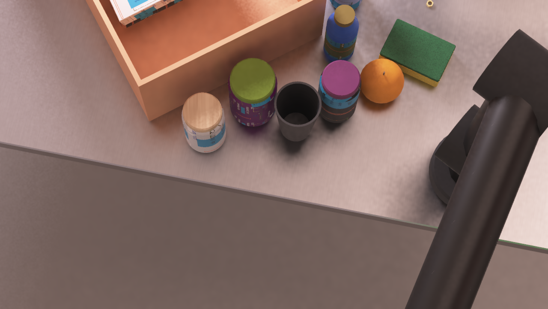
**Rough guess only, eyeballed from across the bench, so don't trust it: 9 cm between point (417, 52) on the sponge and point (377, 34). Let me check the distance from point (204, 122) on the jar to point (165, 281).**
95 cm.

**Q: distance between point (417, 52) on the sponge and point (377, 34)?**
8 cm.

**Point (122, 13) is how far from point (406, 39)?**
43 cm.

